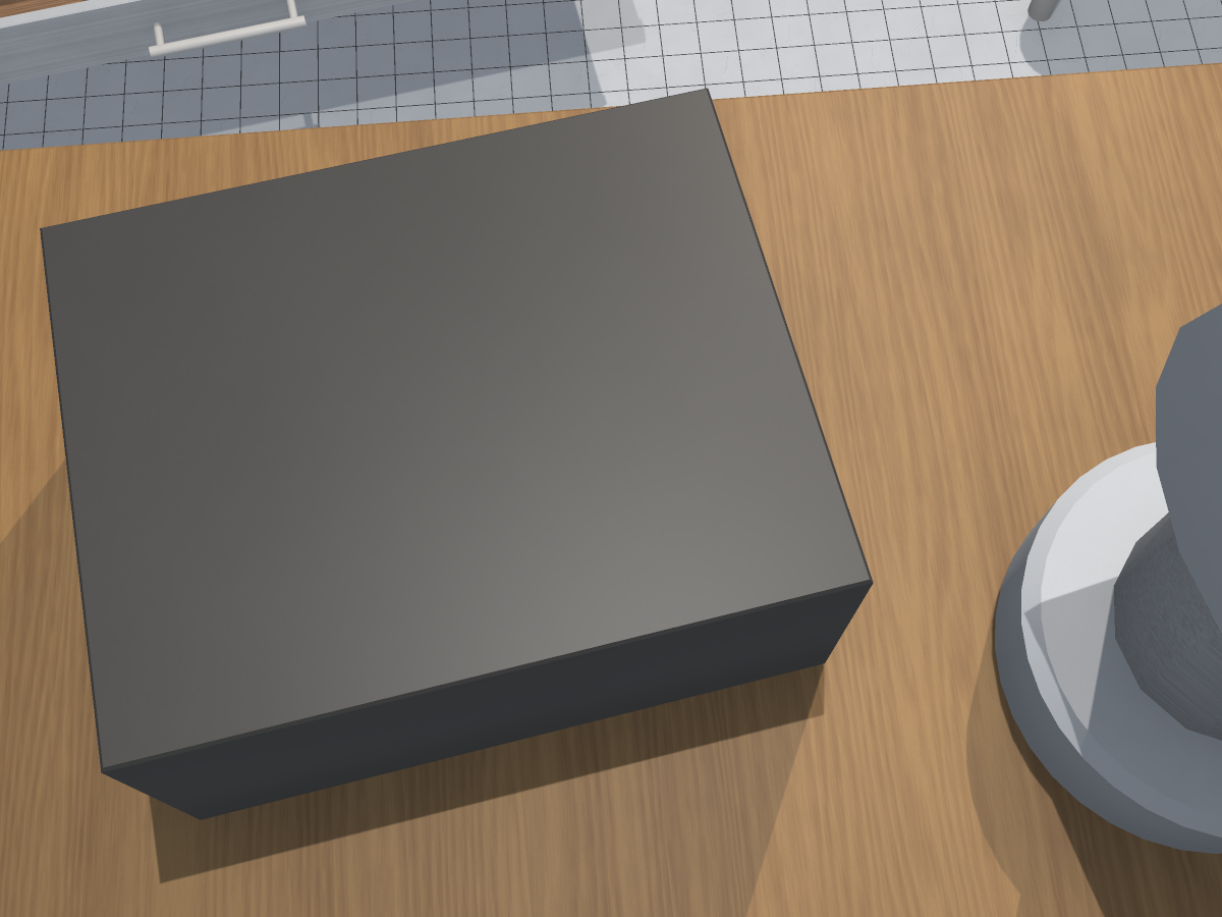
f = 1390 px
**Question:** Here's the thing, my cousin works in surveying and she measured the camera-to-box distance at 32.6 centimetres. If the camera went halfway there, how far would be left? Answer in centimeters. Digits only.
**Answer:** 16.3

